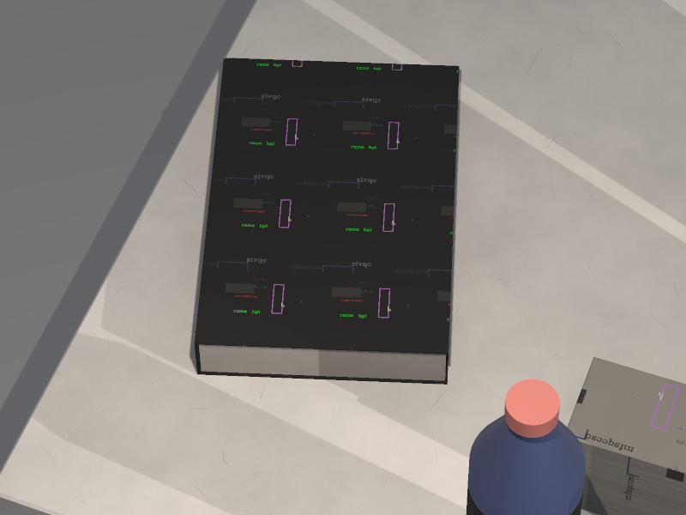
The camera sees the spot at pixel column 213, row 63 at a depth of 2.92 meters.
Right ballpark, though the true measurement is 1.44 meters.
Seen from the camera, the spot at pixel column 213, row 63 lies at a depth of 1.44 meters.
